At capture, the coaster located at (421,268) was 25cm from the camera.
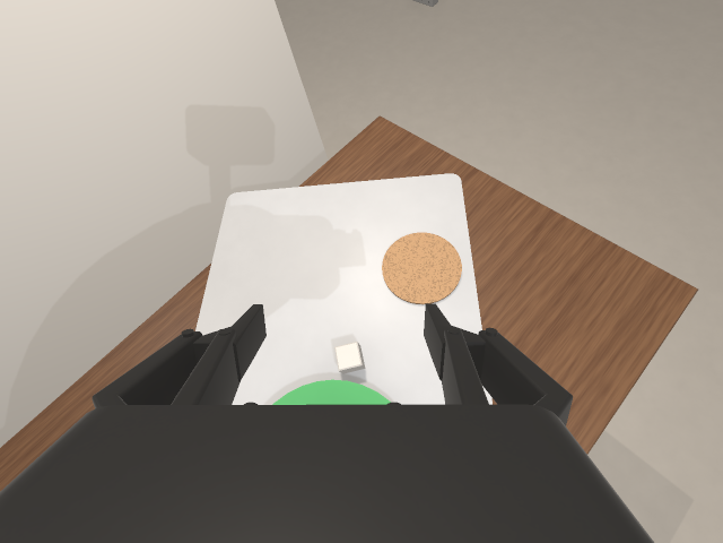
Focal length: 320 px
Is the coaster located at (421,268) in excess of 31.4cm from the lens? No.
